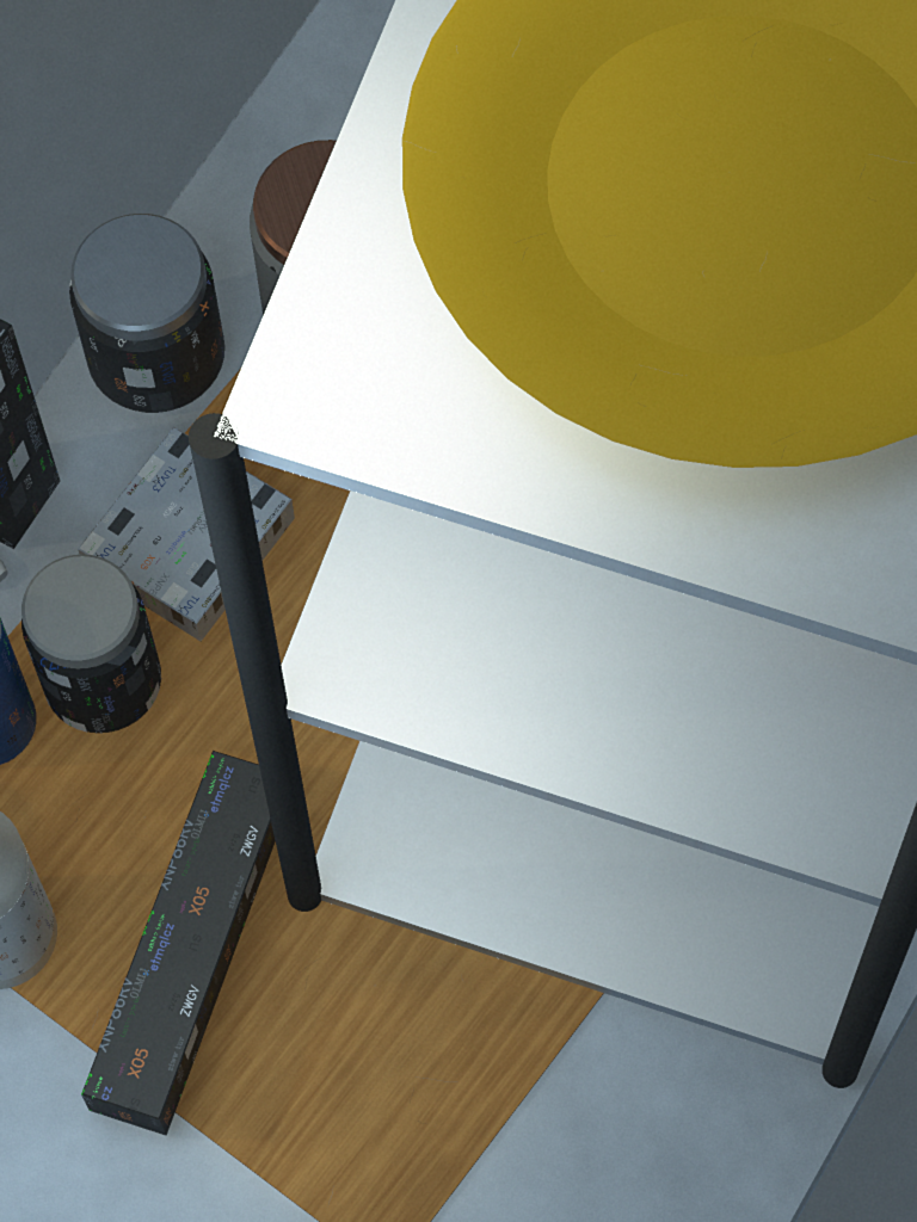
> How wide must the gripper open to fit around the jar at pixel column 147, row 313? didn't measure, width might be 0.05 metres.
0.08 metres
